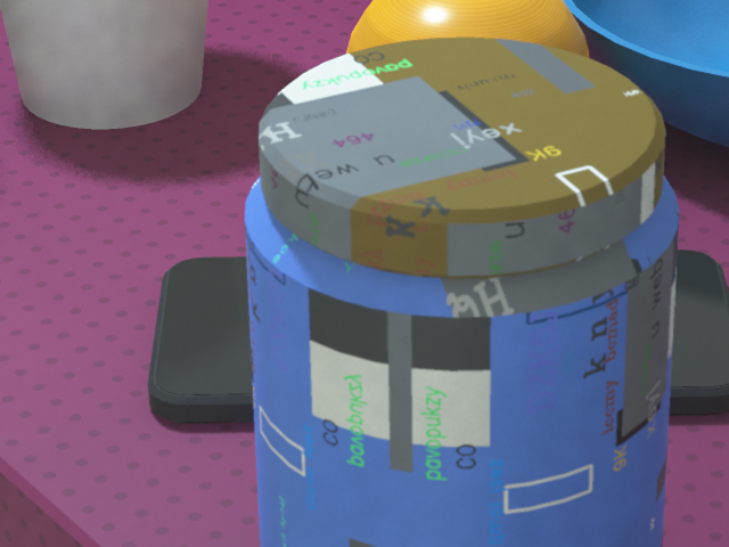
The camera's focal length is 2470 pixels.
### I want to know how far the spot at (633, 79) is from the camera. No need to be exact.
71 centimetres

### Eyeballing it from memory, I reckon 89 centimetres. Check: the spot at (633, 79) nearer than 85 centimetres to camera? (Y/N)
Y

